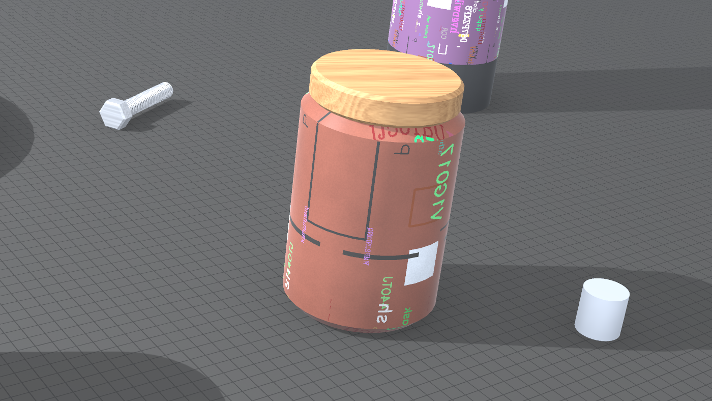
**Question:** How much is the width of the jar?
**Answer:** about 79 millimeters

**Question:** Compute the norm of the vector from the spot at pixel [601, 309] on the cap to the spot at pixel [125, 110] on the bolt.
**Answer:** about 360 millimeters

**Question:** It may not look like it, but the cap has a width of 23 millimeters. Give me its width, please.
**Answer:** 23 millimeters

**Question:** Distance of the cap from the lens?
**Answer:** about 593 millimeters

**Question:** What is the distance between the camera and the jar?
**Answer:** about 541 millimeters

